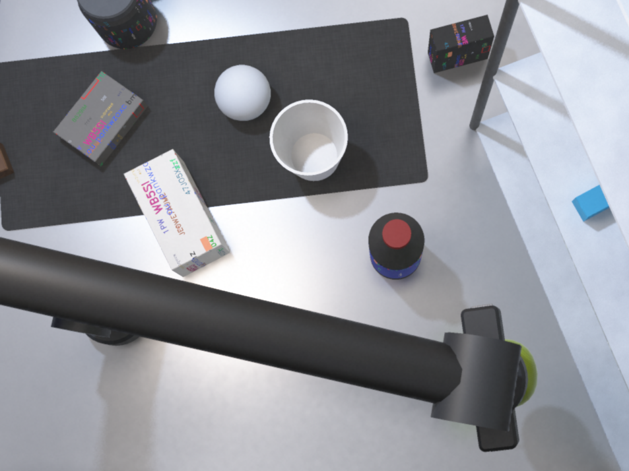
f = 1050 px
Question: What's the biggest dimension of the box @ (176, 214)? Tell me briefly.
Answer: Roughly 13.5 cm at its longest.

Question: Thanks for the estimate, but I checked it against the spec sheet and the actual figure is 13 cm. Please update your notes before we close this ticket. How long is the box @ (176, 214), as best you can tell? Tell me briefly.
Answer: 13 cm.

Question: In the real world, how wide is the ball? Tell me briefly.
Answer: 6.2 cm

